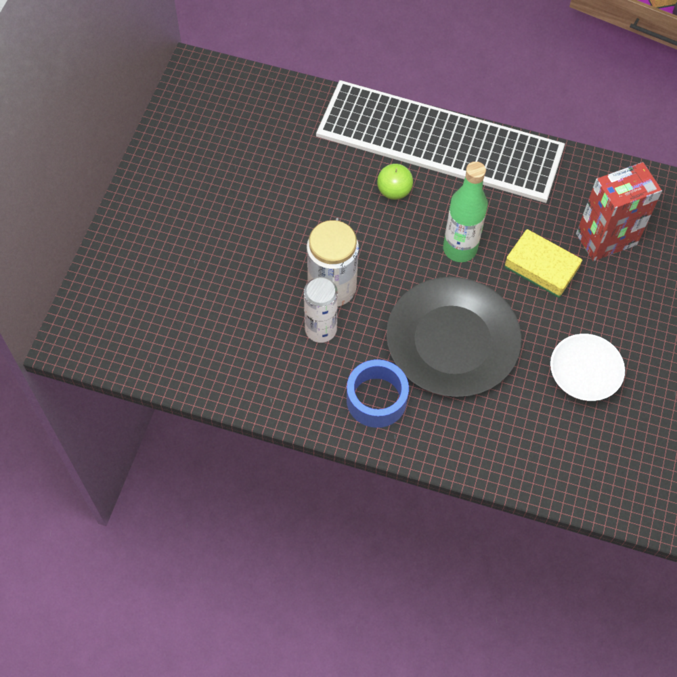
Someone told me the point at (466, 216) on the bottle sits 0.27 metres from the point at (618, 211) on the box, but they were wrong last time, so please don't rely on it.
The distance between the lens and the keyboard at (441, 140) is 2.07 metres.
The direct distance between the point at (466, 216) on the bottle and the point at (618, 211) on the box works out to 0.24 metres.
